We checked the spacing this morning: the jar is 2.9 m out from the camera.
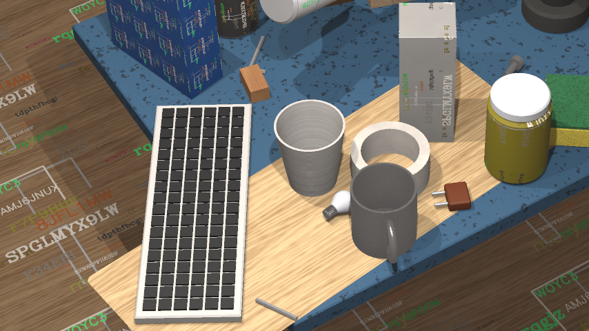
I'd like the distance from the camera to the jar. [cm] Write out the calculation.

Distance: about 290.0 cm (your figure)
Answer: 290.0 cm
